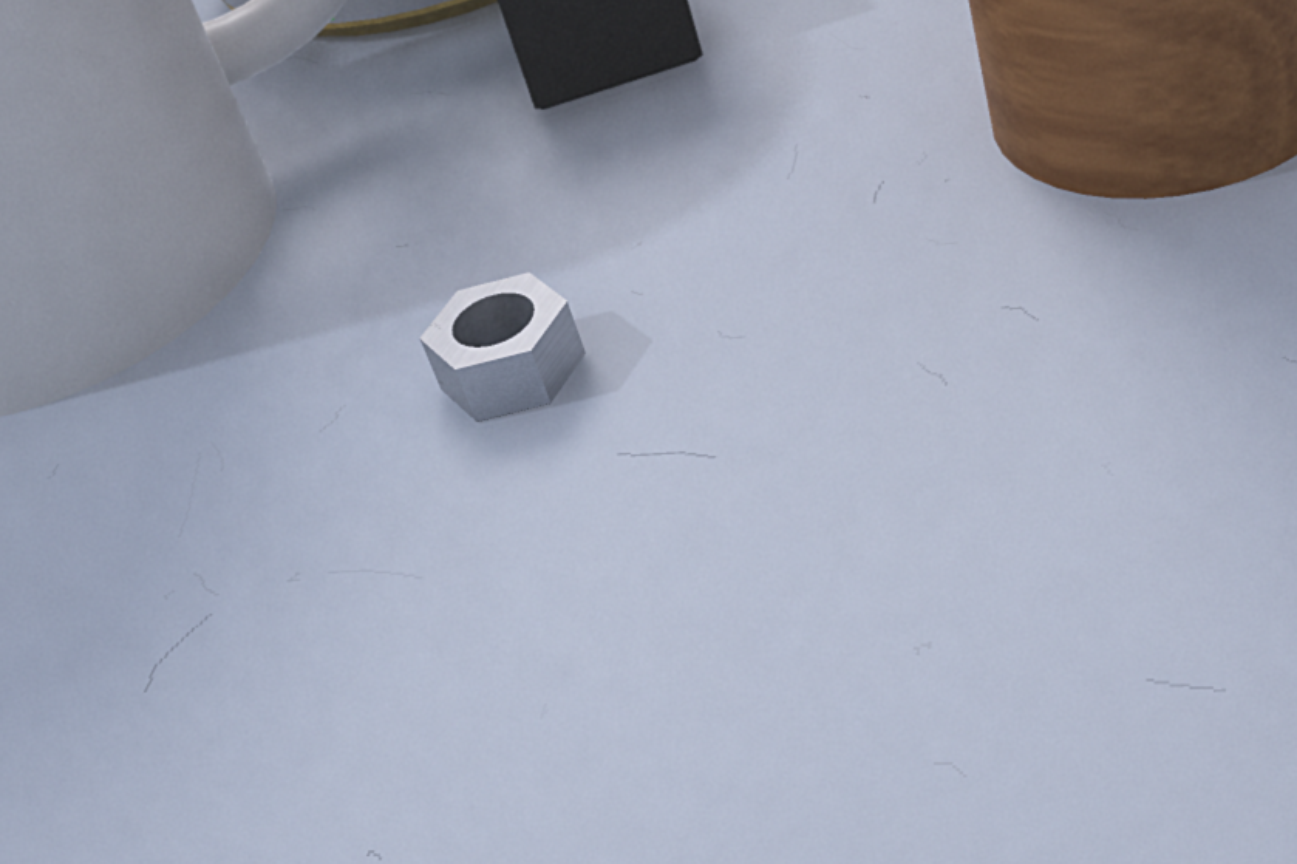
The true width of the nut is 18 mm.
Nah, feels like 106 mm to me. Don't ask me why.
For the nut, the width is 18 mm.
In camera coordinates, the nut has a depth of 226 mm.
